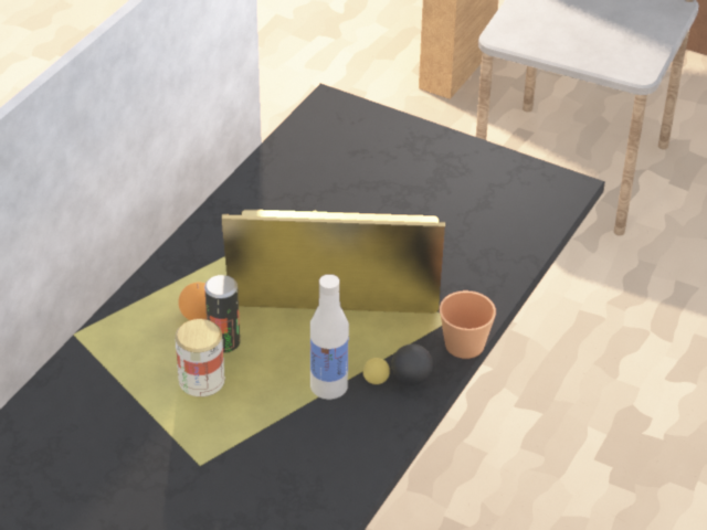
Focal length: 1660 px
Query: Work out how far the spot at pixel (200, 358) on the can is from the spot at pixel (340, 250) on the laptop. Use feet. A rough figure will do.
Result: 1 foot or so.
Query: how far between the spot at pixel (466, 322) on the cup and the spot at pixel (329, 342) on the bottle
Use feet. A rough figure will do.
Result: About 1 foot apart.
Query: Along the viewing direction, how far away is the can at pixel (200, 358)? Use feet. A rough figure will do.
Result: Roughly 9 feet from the viewpoint.
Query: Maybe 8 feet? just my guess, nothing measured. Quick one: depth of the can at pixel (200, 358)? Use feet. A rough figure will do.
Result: 9 feet from the camera.
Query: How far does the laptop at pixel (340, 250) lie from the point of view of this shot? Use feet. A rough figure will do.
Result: Roughly 9 feet from the viewpoint.
